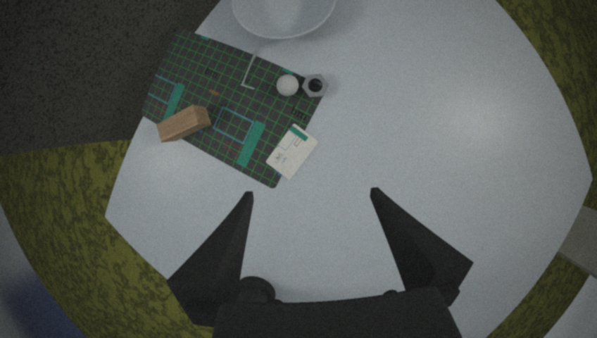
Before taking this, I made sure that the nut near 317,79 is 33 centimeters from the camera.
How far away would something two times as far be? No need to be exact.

66 centimeters

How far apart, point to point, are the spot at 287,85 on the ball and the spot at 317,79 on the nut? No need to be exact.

5 centimeters

